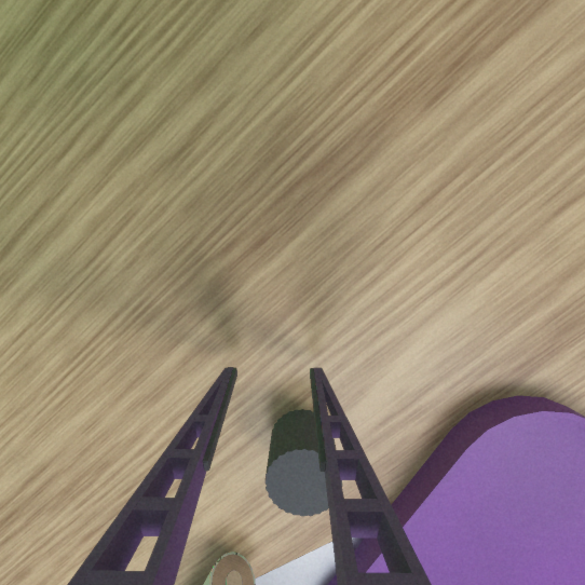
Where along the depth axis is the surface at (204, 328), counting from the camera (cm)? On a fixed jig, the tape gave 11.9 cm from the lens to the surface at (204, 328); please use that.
11.9
